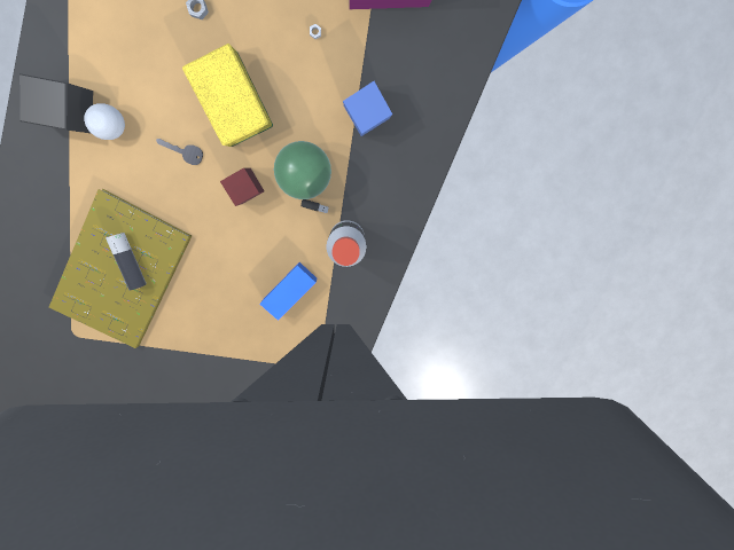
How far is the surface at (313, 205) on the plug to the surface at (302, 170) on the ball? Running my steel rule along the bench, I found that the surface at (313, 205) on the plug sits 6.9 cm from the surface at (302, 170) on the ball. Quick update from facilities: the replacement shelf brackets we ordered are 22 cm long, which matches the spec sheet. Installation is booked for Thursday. 6.9 cm
